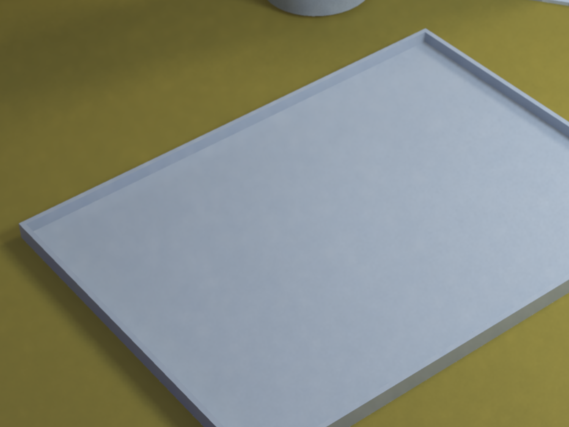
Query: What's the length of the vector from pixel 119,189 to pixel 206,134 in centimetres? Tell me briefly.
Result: 6.5cm or so.
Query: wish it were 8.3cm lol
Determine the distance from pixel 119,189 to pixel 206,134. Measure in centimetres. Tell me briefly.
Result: About 6.5cm.
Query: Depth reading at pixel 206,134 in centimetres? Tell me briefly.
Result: Roughly 91.5cm.
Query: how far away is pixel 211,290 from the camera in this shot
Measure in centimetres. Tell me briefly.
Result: About 82.3cm from the camera.
